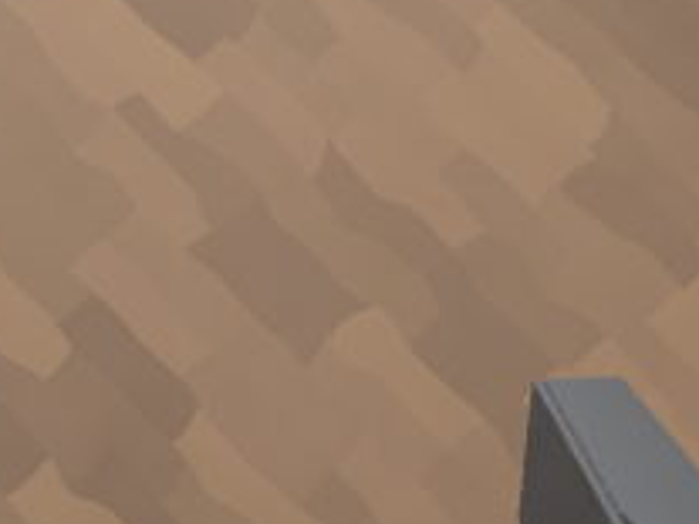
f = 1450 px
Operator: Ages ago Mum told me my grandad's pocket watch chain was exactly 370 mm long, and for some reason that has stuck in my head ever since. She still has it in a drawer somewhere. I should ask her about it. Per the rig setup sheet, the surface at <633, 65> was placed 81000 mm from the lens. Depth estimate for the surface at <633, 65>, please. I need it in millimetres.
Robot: About 347 mm, going by the photo. Is 81000 mm a typo?
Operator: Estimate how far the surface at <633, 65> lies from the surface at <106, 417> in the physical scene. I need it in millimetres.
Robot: ~146 mm
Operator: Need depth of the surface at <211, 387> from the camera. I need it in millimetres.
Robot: ~314 mm
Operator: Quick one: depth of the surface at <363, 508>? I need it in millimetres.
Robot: ~315 mm
